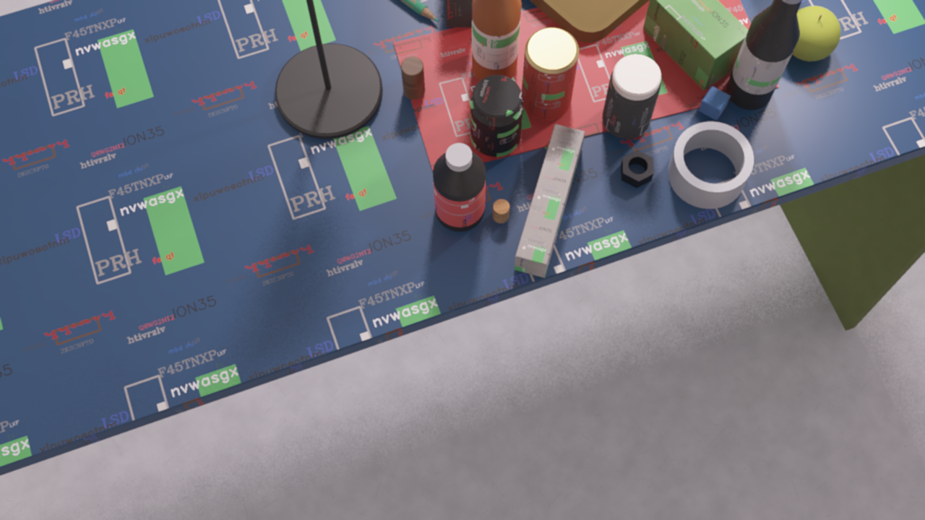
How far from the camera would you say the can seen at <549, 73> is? 140 centimeters
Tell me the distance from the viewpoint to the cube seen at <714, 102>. 148 centimeters
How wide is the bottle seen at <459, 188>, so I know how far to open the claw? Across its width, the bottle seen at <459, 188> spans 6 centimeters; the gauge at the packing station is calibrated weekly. 6 centimeters
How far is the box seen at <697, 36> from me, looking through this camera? 146 centimeters
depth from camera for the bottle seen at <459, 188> 134 centimeters
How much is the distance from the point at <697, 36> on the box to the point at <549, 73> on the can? 21 centimeters
